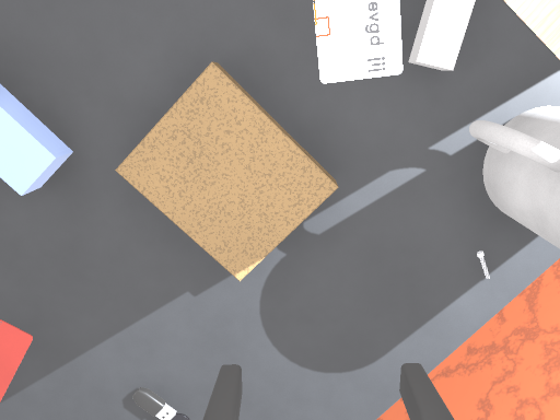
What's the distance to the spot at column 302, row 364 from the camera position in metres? roughly 0.367 m
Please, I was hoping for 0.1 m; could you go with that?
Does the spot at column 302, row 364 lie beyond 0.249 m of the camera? yes
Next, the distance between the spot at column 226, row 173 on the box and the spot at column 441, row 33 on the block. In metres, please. roughly 0.156 m
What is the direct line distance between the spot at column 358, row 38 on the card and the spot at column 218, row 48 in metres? roughly 0.09 m
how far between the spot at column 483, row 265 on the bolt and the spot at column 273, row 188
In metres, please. roughly 0.163 m
